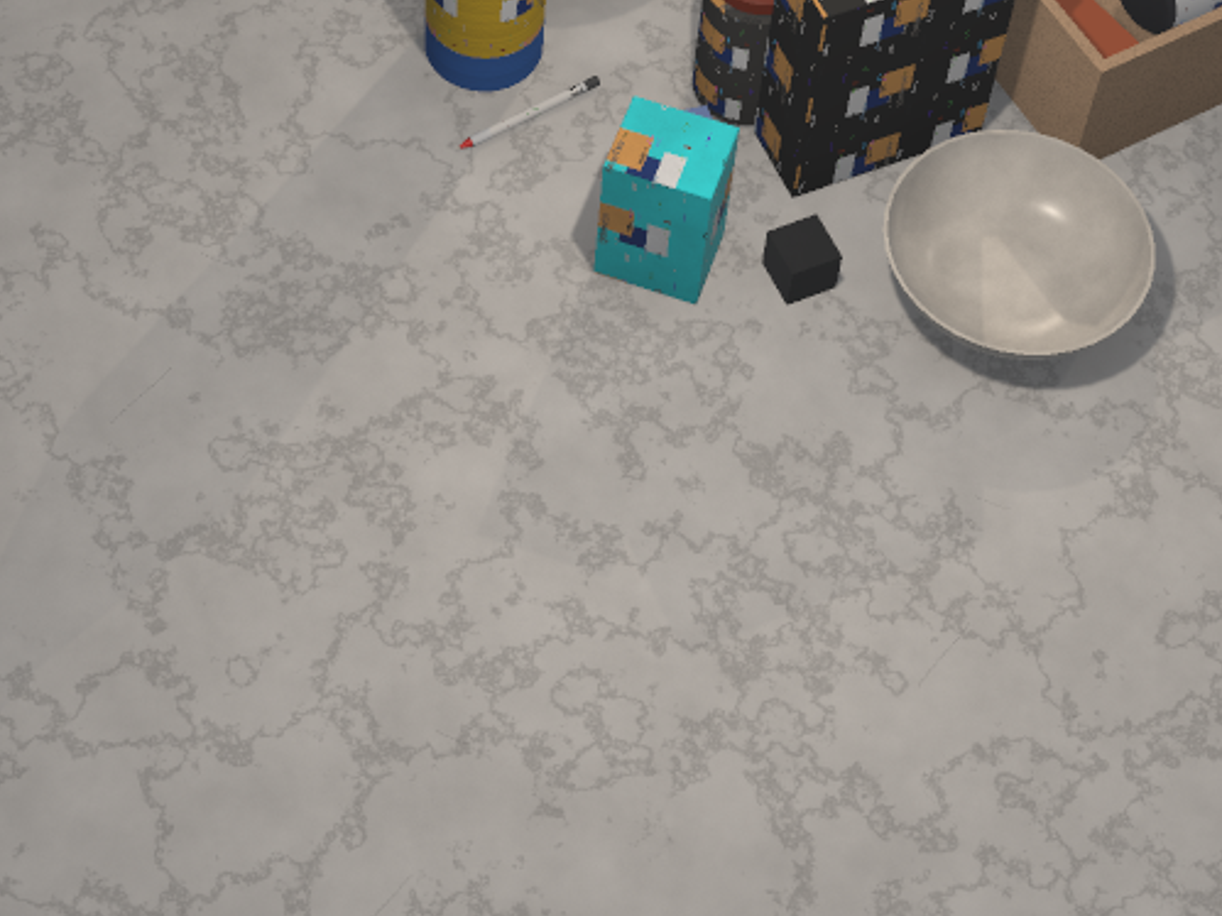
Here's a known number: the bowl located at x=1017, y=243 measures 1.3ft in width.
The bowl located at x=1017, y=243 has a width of 1.3ft.
